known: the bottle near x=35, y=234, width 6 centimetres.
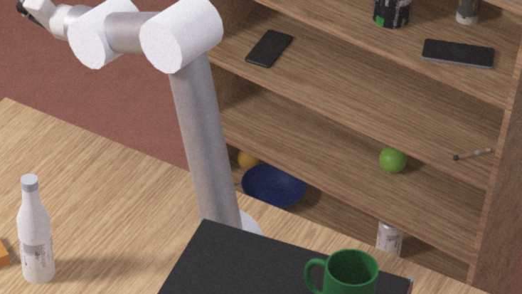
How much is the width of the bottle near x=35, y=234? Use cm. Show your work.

Physical size = 6.0 cm (as stated)
No estimate is needed, so the answer is 6.0 cm.
